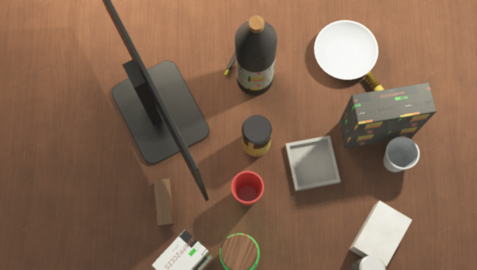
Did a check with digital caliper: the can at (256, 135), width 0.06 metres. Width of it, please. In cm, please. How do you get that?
True size = 6.0 cm (from the question)
No estimate is needed, so the answer is 6.0 cm.
